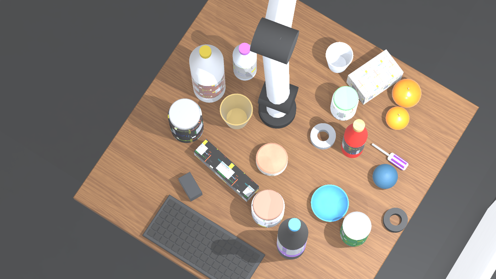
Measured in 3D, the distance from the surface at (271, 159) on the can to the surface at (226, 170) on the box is 12 centimetres.
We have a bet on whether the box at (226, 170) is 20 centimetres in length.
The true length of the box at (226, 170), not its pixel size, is 19 centimetres.
